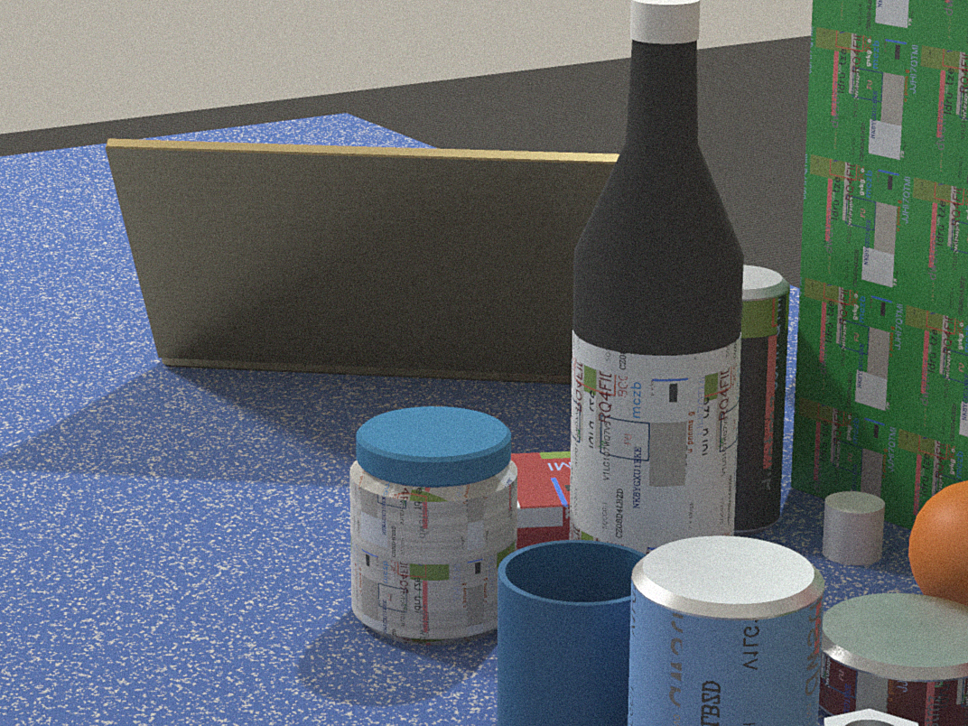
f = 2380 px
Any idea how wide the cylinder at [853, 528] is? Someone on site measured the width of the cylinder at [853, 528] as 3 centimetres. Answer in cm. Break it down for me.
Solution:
Actual span: about 3.0 cm, as given
No estimate is needed, so the answer is 3.0 cm.
